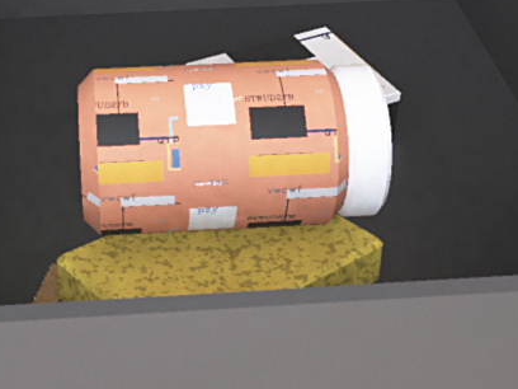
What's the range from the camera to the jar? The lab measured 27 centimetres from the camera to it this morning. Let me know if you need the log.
27 centimetres.
